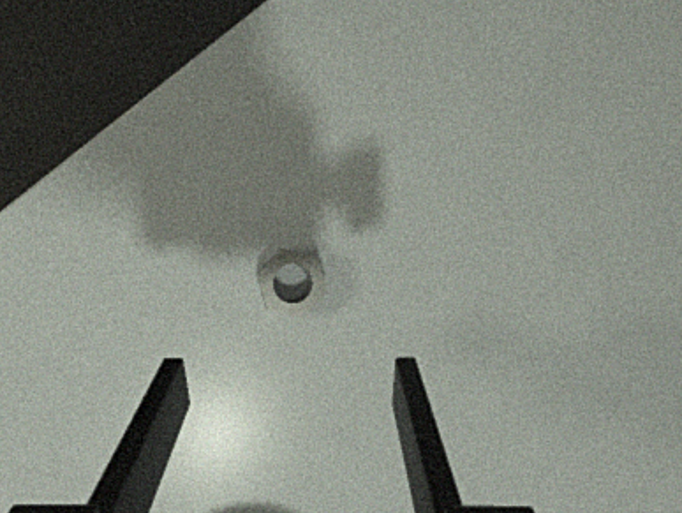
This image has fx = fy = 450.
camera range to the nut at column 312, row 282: 0.232m
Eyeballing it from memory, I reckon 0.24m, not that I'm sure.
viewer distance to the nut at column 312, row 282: 0.232m
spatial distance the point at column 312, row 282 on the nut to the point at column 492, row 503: 0.18m
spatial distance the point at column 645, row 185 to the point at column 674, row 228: 0.034m
